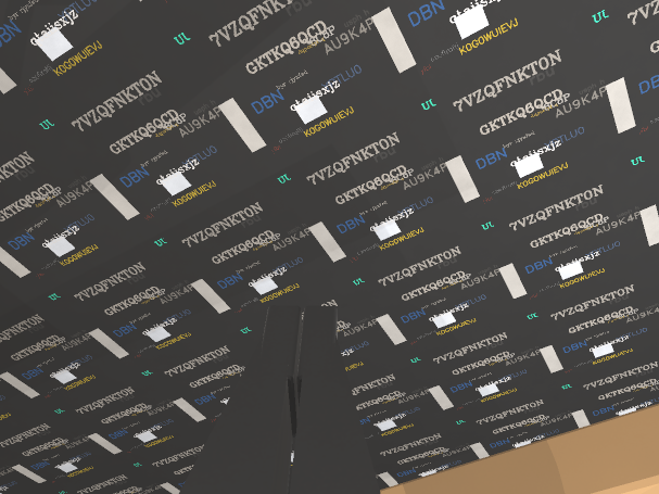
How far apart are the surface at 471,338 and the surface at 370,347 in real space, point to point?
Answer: 247 millimetres
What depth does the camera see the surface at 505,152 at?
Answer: 1047 millimetres
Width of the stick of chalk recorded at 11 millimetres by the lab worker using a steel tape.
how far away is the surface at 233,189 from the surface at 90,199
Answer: 282 millimetres
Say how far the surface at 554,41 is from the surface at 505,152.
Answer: 209 millimetres
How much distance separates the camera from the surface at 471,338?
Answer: 1354 millimetres
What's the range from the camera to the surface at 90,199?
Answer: 1109 millimetres
